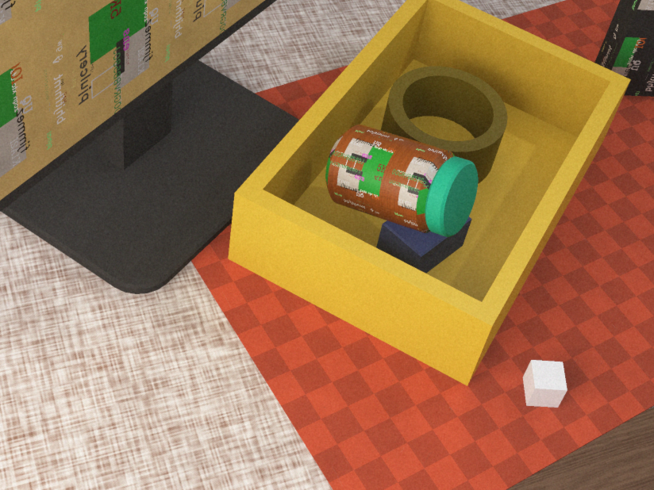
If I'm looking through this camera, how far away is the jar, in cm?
The camera is separated from the jar by 78.4 centimeters.
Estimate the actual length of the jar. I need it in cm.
The longest visible dimension of the jar is 11.2 centimeters.
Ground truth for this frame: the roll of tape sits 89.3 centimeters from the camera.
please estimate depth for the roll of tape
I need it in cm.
Along the camera's viewing axis, the roll of tape is 89.3 centimeters out.
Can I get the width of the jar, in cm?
In reality, the jar is 5.8 centimeters wide.
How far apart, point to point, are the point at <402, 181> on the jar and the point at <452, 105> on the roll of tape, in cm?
From the point at <402, 181> on the jar to the point at <452, 105> on the roll of tape it is 16.8 centimeters.
